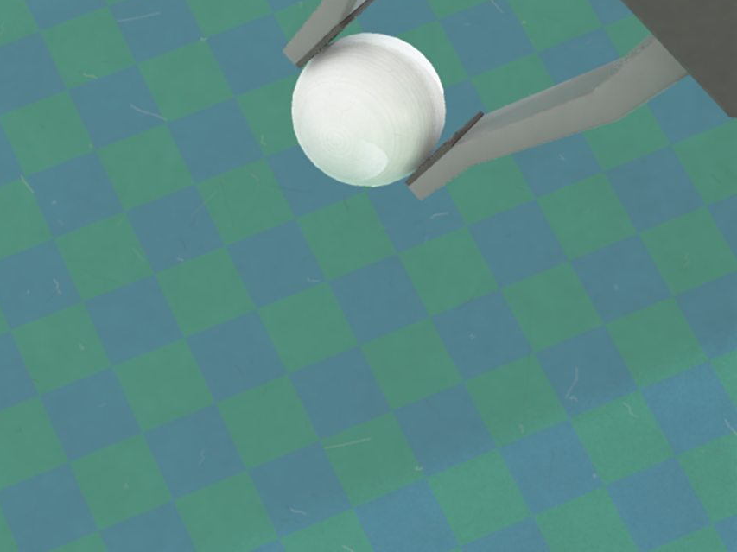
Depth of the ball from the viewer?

It's roughly 86.3 cm from the lens.

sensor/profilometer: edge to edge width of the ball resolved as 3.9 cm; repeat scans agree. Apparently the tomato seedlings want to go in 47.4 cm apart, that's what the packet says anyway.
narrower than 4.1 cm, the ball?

Yes.

